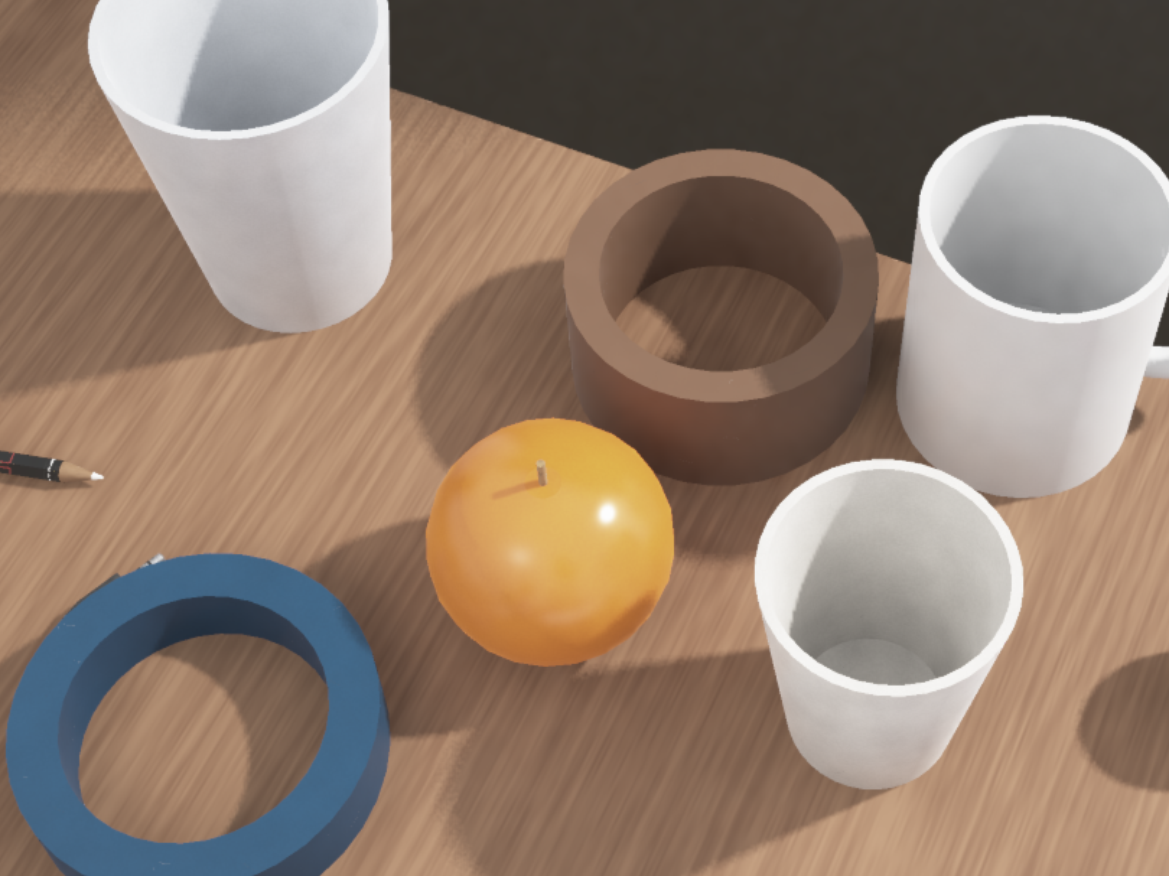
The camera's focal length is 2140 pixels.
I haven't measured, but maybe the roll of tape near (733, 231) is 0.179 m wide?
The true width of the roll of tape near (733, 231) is 0.094 m.
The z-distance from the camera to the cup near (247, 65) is 0.695 m.
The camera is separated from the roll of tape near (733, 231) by 0.708 m.
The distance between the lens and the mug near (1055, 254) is 0.685 m.
